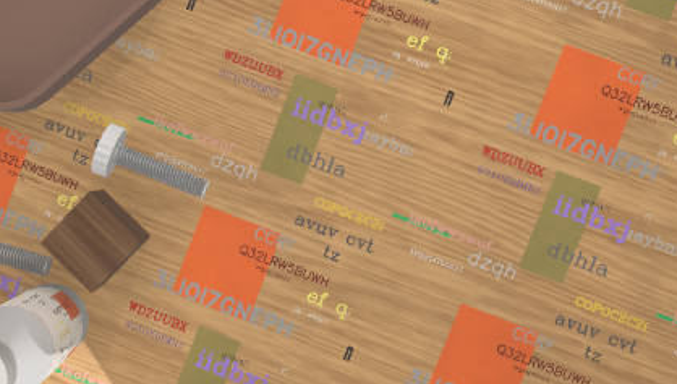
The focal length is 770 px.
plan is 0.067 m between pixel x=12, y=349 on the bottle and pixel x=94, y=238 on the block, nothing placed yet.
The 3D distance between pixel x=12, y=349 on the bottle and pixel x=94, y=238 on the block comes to 0.083 m.
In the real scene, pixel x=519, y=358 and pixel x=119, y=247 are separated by 0.227 m, point to point.
